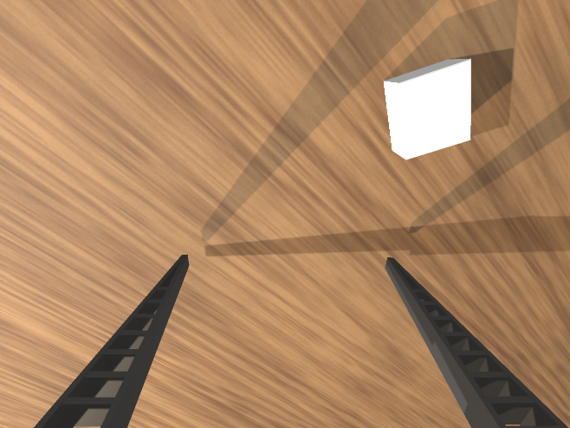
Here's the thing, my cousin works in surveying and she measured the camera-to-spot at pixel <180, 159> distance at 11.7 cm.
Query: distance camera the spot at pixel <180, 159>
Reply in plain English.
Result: The camera sees the spot at pixel <180, 159> at a depth of 11.7 cm.
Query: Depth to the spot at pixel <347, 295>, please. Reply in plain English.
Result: The spot at pixel <347, 295> has a depth from the camera of 15.5 cm.
